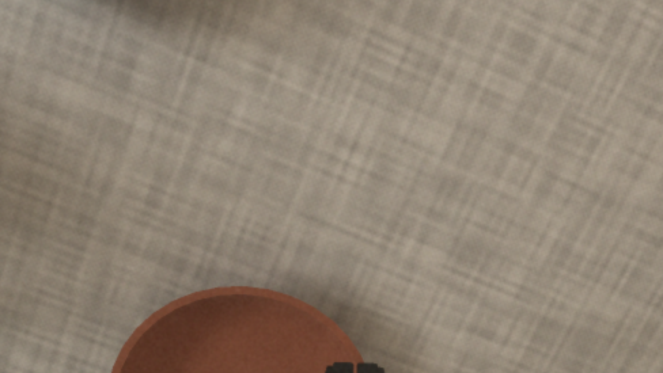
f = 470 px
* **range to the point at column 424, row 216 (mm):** 176
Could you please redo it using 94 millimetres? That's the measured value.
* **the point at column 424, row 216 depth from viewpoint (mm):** 94
